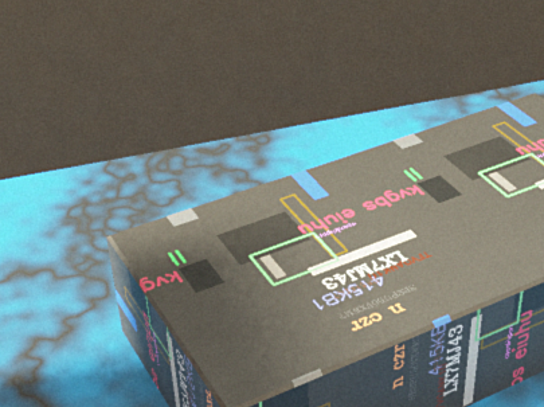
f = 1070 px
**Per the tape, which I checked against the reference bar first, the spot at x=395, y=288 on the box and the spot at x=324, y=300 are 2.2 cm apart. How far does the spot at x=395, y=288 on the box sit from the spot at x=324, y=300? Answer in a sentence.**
I get 2.2 cm.

